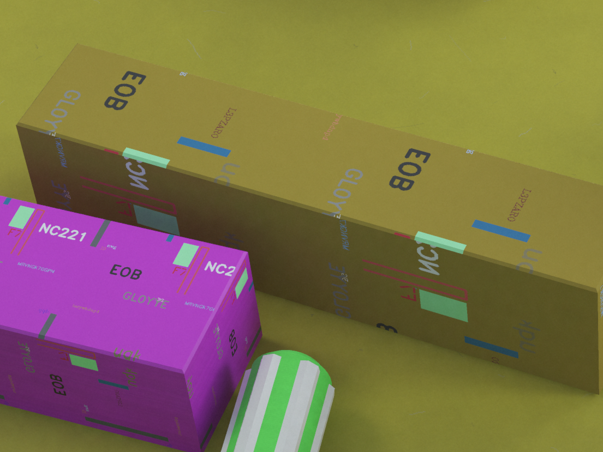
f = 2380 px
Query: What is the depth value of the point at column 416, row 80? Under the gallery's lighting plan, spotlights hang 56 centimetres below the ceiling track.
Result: Around 78.9 centimetres.
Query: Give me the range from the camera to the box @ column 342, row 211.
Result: Around 68.8 centimetres.
